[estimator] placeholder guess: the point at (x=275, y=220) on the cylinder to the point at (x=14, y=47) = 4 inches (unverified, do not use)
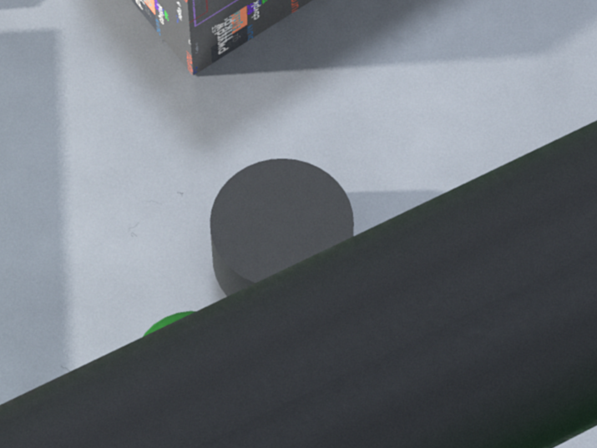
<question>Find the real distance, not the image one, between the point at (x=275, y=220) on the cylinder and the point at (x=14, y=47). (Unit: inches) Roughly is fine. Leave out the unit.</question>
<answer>5</answer>
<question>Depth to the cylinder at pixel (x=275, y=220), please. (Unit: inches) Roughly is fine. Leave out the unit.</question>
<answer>35</answer>
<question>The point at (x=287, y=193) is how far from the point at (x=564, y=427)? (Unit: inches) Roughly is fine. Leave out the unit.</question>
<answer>19</answer>
